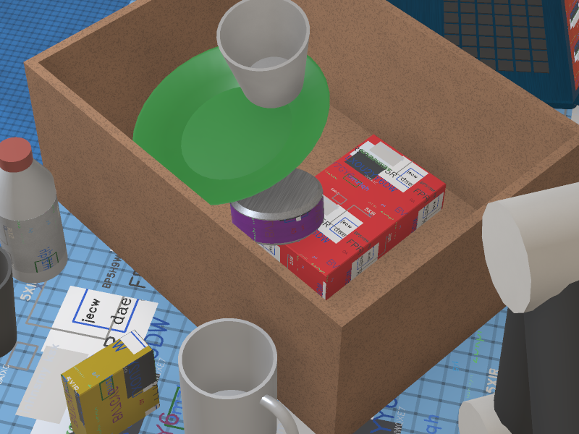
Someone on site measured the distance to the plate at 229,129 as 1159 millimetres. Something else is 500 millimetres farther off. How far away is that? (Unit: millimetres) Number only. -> 1659
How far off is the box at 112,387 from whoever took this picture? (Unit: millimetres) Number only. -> 988
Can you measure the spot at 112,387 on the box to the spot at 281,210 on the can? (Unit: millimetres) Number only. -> 213
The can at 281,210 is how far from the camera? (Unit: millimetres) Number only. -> 1085
